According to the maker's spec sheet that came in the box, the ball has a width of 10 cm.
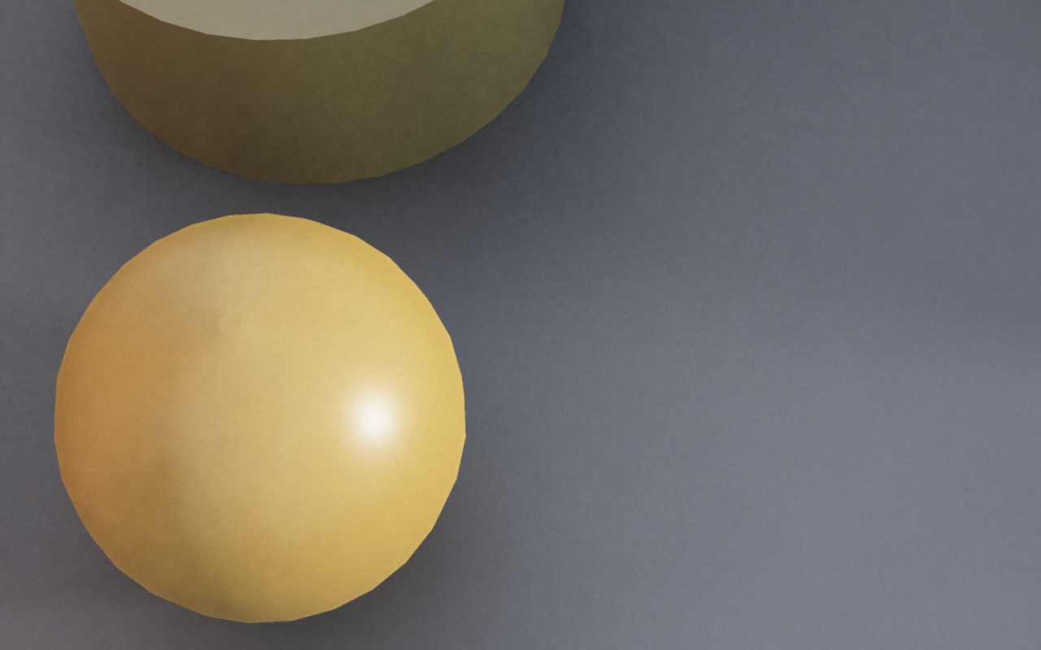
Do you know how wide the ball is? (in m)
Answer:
The width across the ball works out to 0.1 m.
